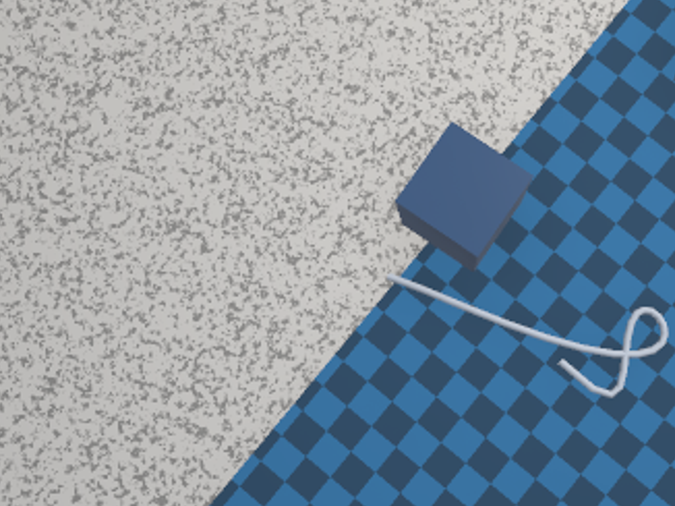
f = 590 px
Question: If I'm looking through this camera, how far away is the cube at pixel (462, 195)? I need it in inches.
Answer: about 10.3 inches

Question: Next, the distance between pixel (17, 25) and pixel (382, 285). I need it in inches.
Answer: about 9.7 inches

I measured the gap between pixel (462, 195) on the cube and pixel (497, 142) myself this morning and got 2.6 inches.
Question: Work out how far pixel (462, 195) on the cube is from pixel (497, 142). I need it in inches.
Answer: 2.6 inches

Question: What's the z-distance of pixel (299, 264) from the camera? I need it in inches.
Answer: about 12.3 inches

